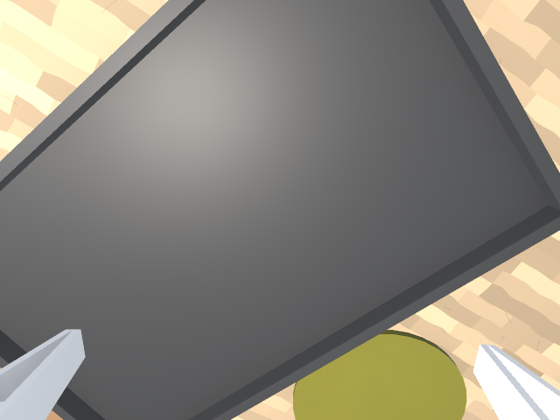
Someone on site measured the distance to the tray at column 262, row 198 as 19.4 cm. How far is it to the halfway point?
9.7 cm
